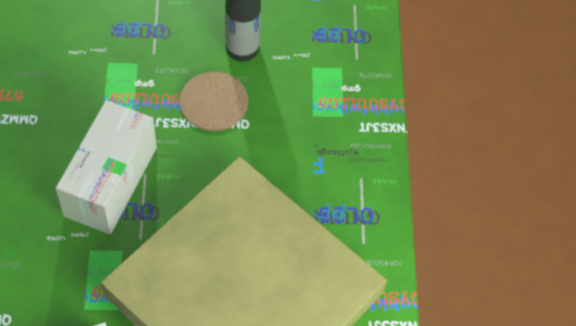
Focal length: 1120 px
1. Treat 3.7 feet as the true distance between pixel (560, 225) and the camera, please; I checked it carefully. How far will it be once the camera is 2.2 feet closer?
1.5 feet
